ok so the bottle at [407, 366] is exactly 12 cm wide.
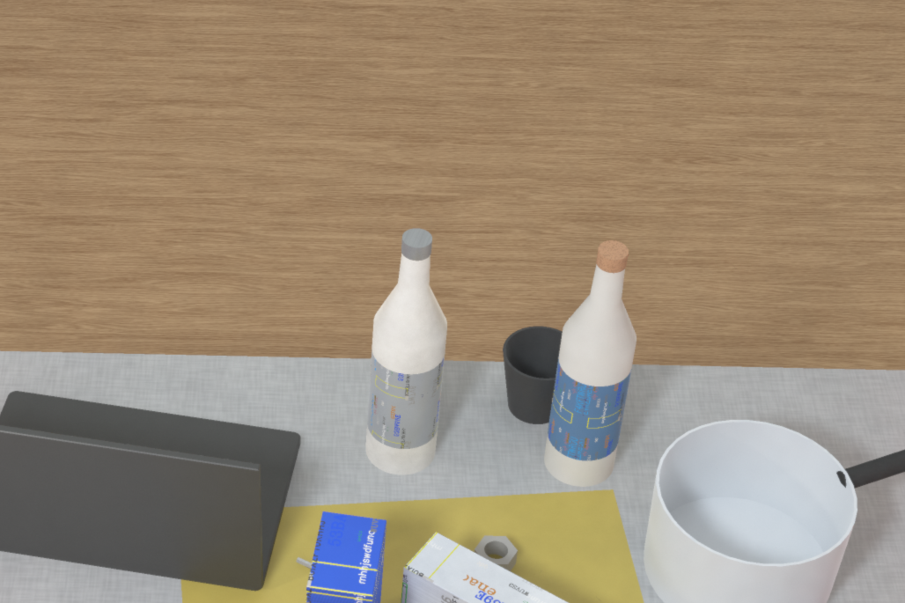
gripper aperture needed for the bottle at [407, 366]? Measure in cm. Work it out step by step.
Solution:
Actual size = 12.0 cm (your figure)
So the width is 12.0 cm.
